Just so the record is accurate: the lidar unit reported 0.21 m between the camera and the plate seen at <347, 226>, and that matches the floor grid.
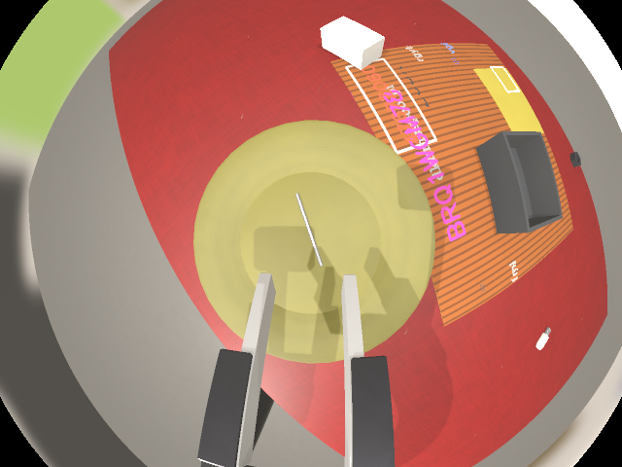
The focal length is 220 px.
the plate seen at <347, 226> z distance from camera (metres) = 0.21
